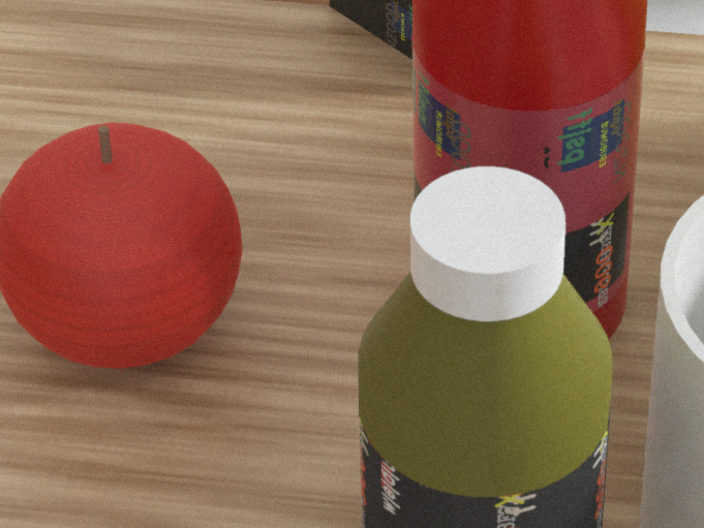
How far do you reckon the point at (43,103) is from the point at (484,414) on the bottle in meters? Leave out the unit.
0.256
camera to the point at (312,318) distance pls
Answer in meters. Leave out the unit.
0.676
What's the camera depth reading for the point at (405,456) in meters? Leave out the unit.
0.532
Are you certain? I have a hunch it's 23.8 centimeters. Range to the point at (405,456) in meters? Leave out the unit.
0.532
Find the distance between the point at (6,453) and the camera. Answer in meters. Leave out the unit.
0.646
